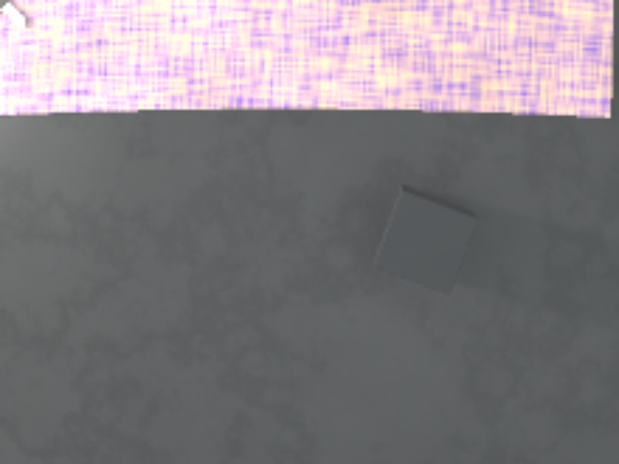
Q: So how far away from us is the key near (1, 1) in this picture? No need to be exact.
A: Around 41 cm
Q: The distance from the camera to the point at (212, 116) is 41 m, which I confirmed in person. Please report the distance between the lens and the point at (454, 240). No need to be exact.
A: Around 37 cm
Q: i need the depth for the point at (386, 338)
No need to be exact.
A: Around 42 cm
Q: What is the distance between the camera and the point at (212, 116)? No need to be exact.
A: 41 m can't be right. It looks like about 41 cm.
